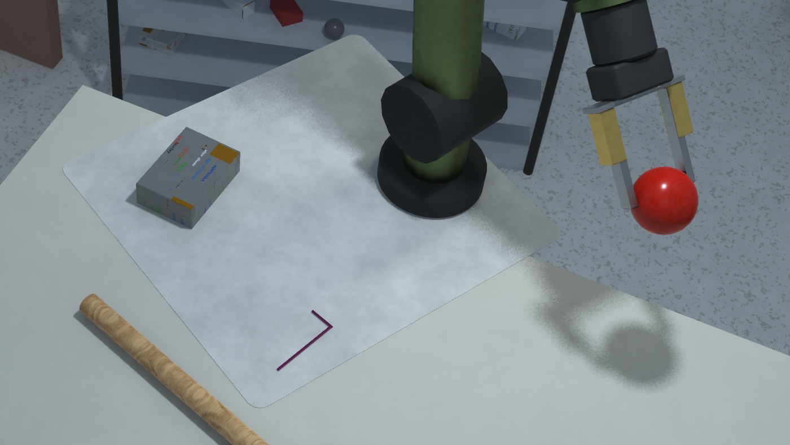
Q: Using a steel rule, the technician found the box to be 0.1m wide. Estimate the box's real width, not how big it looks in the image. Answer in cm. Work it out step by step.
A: Physical size = 10.0 cm (from the question)
So the width is 10.0 cm.
